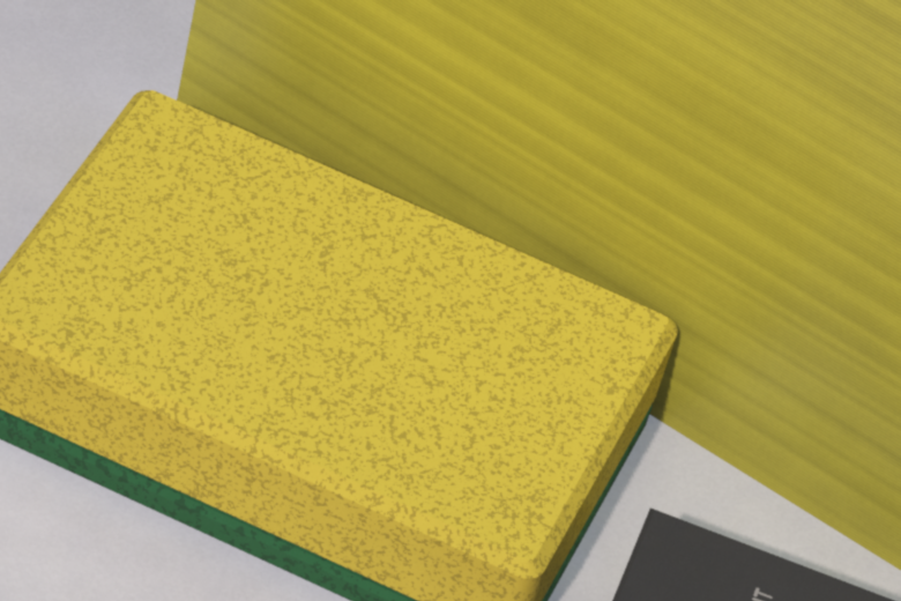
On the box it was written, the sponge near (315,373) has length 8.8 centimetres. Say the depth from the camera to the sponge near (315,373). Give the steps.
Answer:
Actual span = 8.8 cm (your figure)
Edge pixels: (26, 236), (601, 501)
Span in the image = sqrt((601 - 26)^2 + (501 - 236)^2) = 633 px
Focal length ≈ 3930 px
Distance = focal length * actual span / span in the image = 3930 * 8.8 / 633 = 54.6 cm
